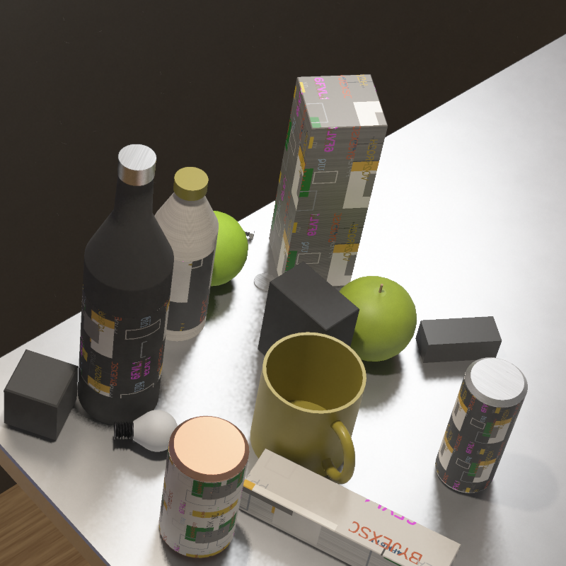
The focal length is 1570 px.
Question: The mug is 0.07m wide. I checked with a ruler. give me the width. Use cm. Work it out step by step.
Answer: True size = 7.0 cm, as given
So the width is 7.0 cm.
